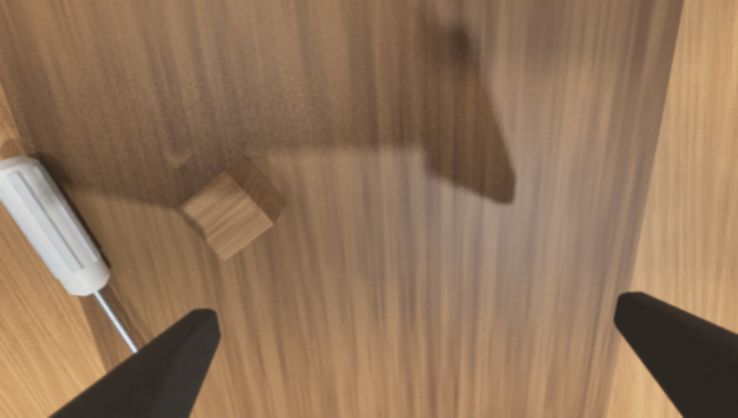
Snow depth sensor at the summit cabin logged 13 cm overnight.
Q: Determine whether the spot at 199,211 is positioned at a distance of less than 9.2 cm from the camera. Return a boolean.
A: False
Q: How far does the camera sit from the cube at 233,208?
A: 11.7 cm
